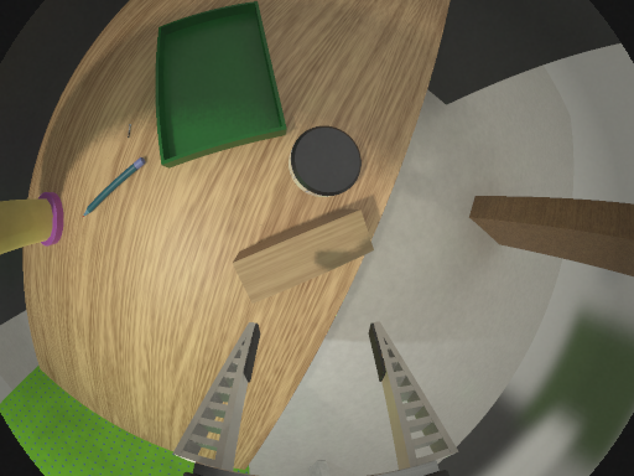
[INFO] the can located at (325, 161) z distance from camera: 244 millimetres
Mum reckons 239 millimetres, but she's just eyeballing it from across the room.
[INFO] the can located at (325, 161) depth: 244 millimetres
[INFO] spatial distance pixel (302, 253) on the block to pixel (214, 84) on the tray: 250 millimetres
